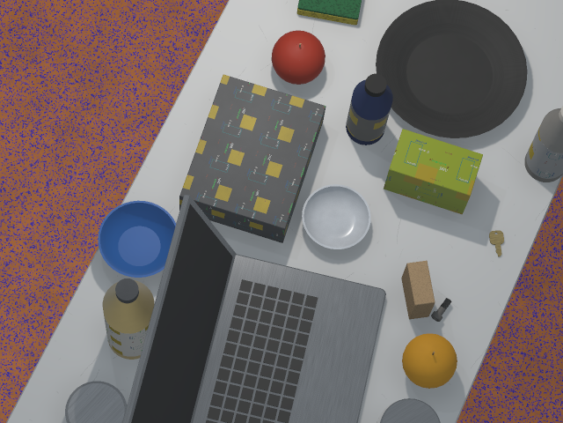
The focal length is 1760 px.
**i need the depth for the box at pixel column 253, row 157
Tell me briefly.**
Its depth is about 2.5 m.

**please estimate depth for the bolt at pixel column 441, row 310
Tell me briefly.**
2.49 m, roughly.

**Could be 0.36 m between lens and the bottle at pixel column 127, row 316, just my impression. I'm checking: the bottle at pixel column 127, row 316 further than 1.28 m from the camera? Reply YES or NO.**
YES

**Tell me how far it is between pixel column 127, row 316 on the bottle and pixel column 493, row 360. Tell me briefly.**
I get 1.08 m.

